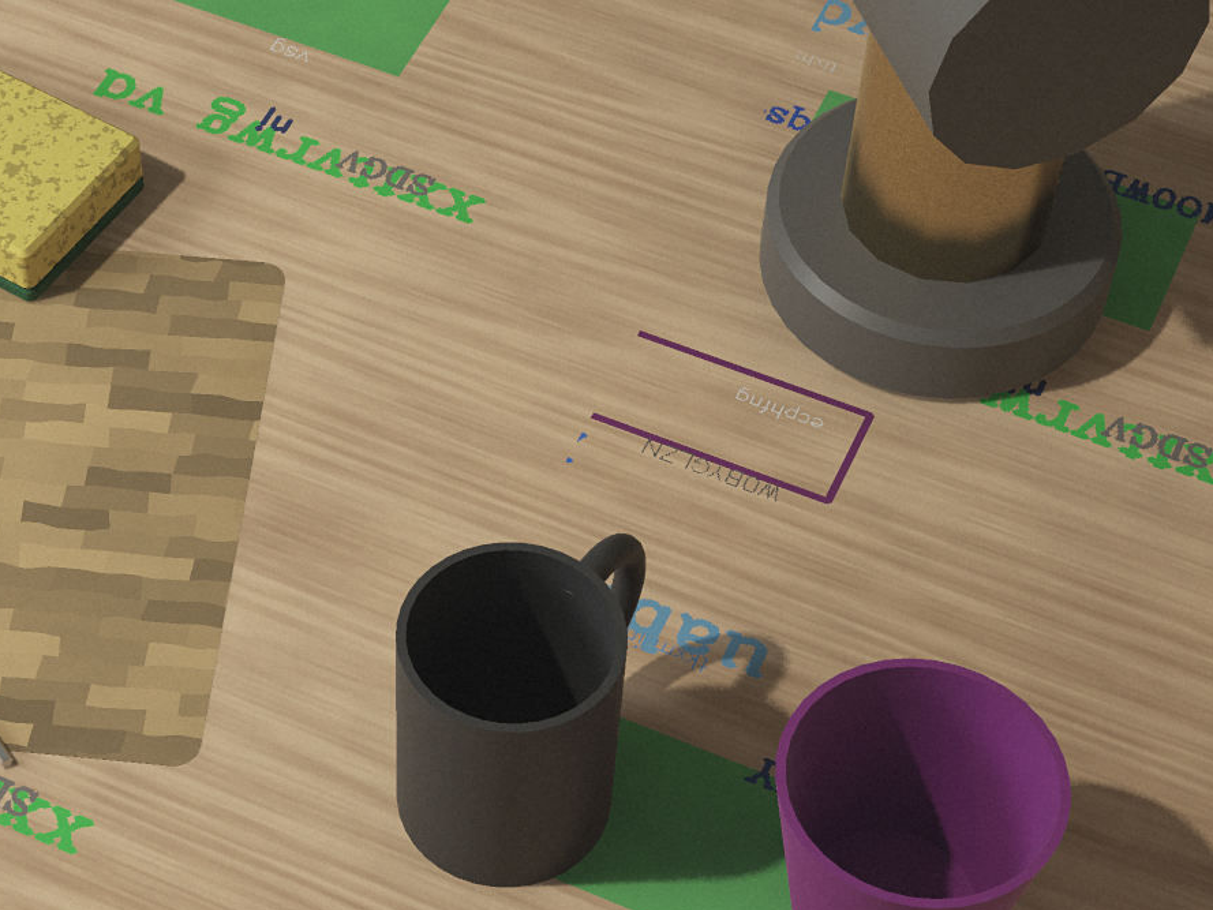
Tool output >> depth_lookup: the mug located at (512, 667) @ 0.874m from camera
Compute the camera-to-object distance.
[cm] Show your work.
Distance from the camera = 87.4 cm (as stated)
No estimate is needed, so the answer is 87.4 cm.
